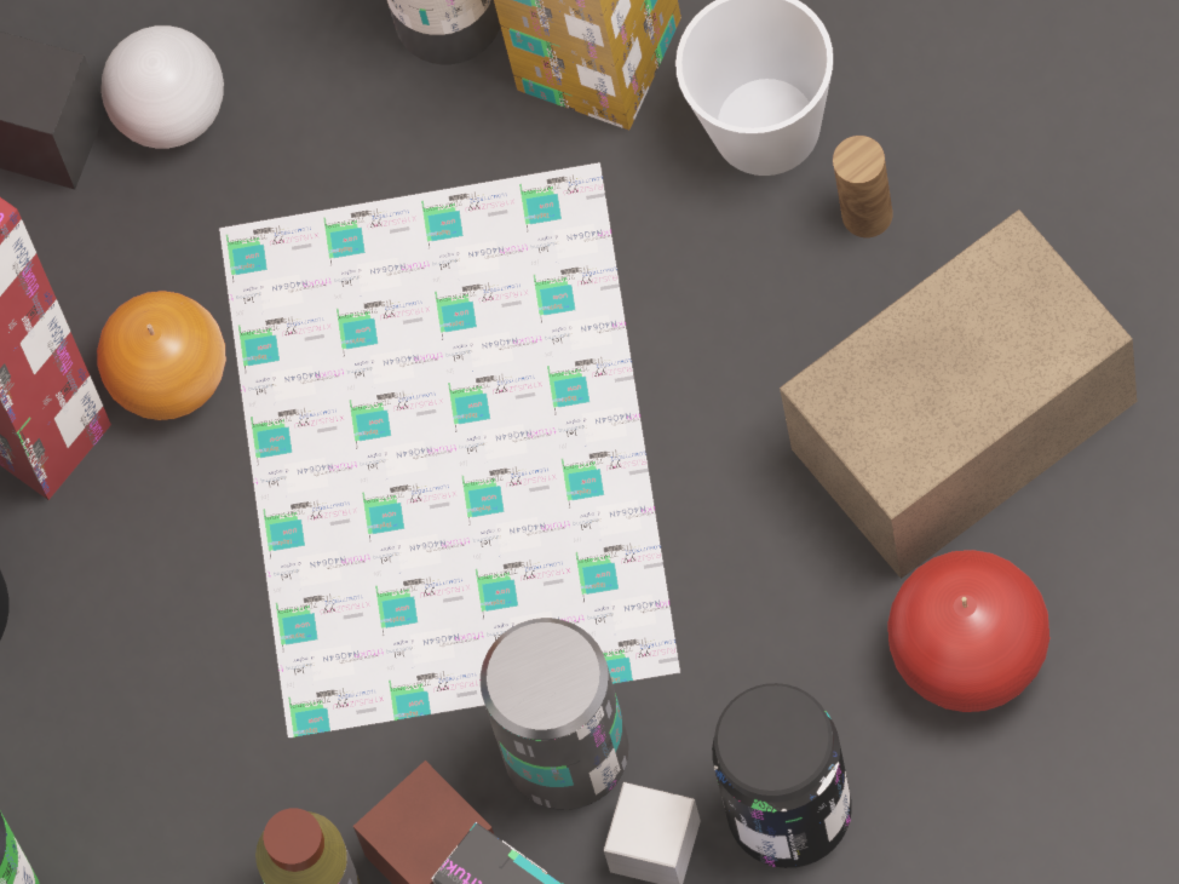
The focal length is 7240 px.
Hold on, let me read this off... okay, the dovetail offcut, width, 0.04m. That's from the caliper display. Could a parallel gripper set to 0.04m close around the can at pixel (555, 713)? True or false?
False.

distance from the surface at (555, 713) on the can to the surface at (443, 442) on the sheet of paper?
0.24m.

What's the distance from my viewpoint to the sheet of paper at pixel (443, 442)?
3.88m.

